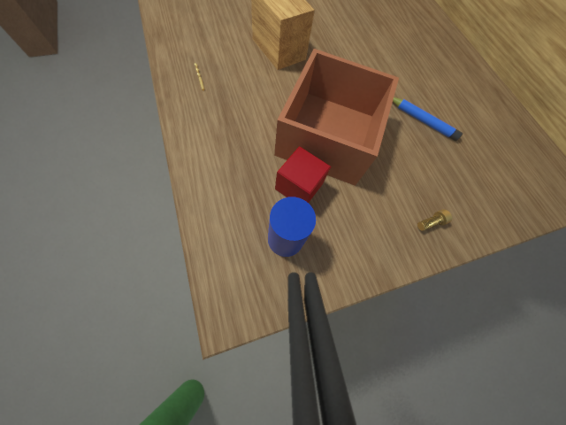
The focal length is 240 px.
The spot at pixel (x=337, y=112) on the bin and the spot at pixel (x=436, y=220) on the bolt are 20.5 cm apart.
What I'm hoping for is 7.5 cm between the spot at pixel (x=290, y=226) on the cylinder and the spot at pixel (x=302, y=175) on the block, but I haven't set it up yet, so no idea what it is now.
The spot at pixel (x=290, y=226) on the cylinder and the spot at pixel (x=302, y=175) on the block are 7.6 cm apart.
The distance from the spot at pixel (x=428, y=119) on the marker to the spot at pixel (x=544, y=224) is 21.1 cm.
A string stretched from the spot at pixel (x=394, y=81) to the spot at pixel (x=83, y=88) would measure 153 cm.
